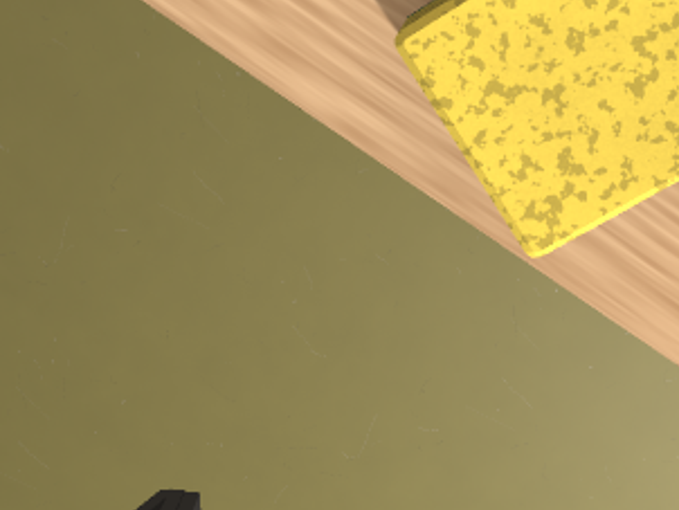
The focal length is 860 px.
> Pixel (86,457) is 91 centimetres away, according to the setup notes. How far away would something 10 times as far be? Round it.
910 centimetres.
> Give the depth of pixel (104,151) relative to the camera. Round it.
79 centimetres.
